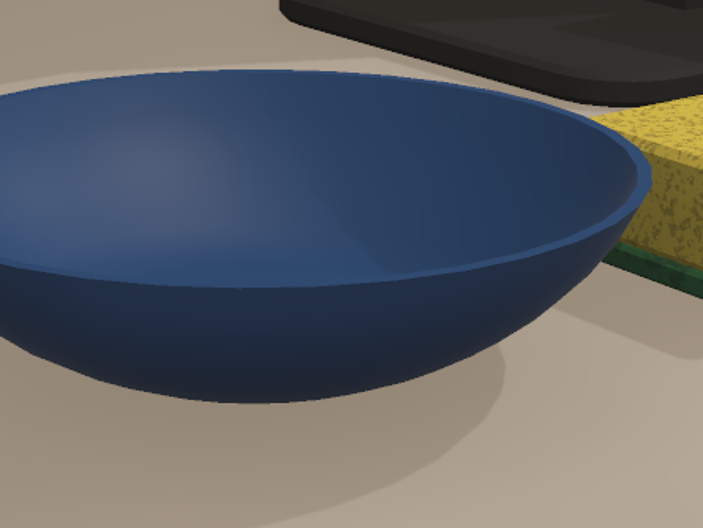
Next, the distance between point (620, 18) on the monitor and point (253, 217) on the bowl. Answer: 0.237 m.
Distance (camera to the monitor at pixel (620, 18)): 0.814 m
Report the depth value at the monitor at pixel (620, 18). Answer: 0.814 m.
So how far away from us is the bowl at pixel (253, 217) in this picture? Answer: 0.61 m.
